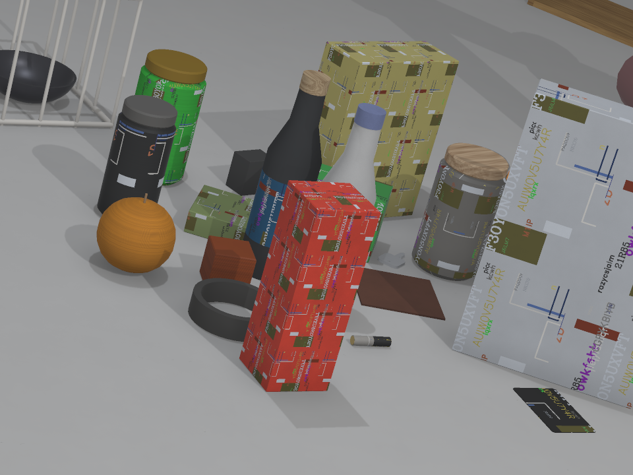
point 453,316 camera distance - 2.13 m.
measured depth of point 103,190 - 2.12 m.
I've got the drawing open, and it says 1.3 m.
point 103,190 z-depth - 1.3 m.
